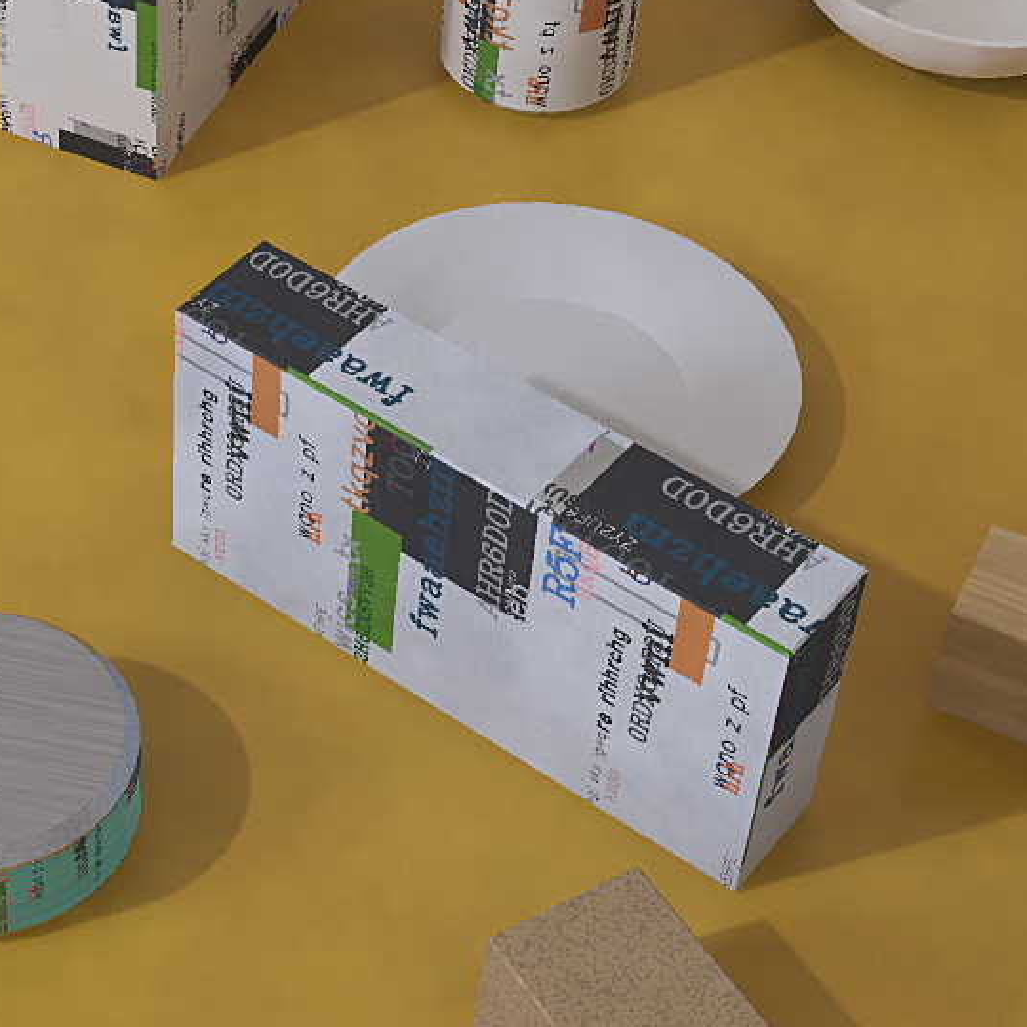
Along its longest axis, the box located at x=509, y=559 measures 19.5 centimetres.
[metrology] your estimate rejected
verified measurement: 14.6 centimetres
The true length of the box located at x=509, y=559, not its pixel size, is 14.6 centimetres.
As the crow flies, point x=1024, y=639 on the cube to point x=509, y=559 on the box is 10.8 centimetres.
